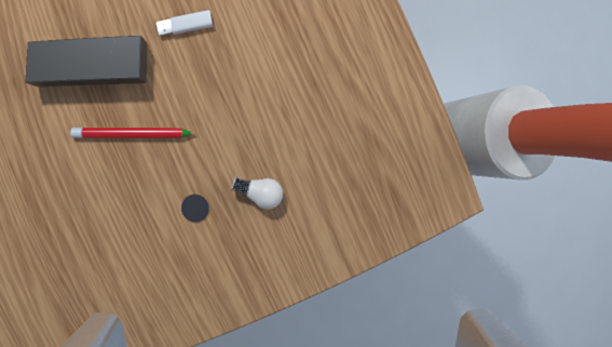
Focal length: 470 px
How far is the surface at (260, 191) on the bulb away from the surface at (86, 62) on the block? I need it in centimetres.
17.8 cm

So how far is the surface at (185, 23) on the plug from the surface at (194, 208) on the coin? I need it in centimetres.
15.7 cm

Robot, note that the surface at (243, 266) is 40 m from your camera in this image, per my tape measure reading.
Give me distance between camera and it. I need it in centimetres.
It looks closer to 39.8 cm, so I'd double-check that 40 m.

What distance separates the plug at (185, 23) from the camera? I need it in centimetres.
37.2 cm

